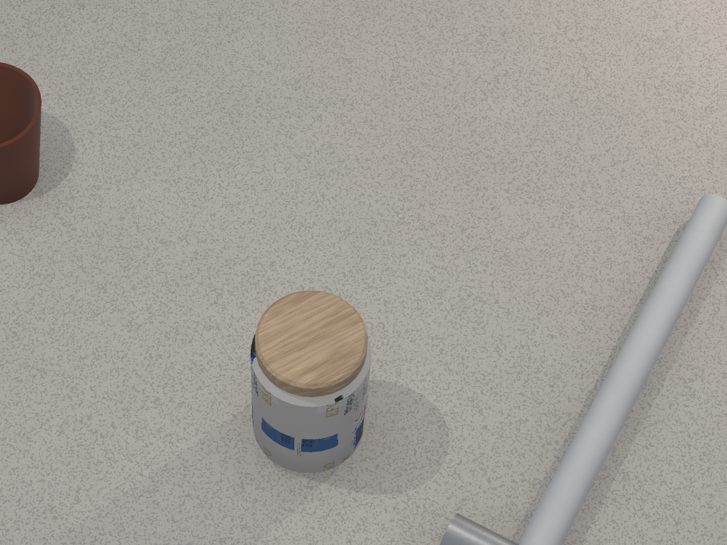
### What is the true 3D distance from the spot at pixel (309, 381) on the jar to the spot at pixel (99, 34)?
418 mm

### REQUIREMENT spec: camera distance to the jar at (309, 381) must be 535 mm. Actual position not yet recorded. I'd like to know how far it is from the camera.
991 mm

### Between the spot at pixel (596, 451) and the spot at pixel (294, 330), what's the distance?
222 mm

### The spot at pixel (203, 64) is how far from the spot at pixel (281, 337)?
337 mm

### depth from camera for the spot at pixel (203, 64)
1268 mm

